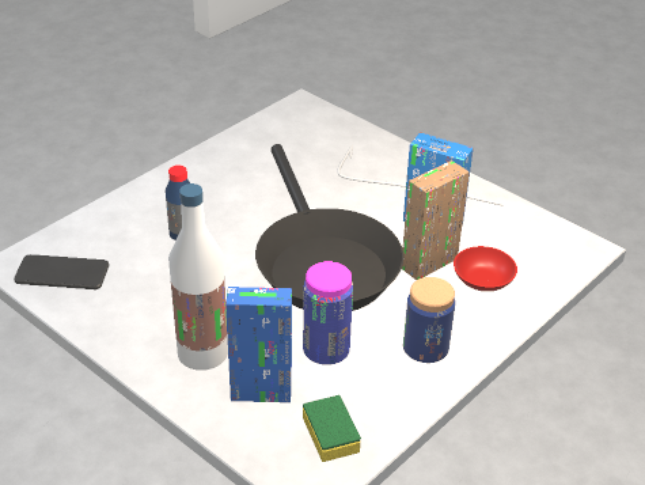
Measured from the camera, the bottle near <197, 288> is 1.45 metres away.
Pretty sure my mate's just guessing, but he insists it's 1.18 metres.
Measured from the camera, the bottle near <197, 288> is 1.45 metres away.
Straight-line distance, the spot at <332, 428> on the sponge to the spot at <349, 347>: 0.18 metres.
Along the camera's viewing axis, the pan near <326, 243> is 1.78 metres out.
